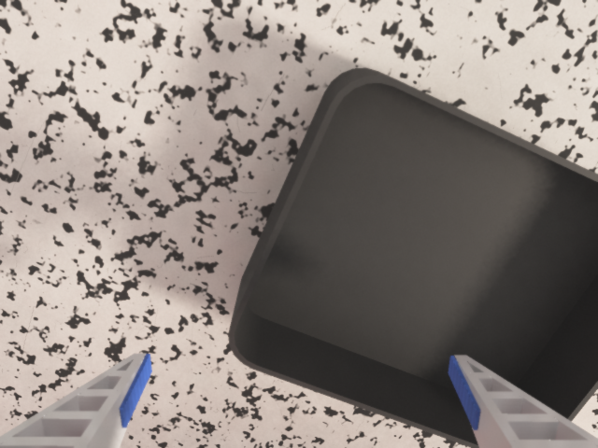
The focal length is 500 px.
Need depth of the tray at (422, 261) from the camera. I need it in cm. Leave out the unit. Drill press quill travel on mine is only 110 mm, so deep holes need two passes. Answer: 18.8
